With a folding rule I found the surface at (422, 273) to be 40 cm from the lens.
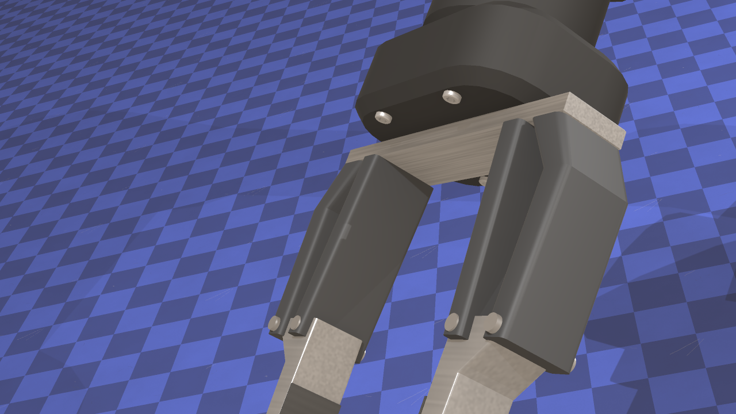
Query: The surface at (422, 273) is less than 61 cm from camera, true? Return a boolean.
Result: true
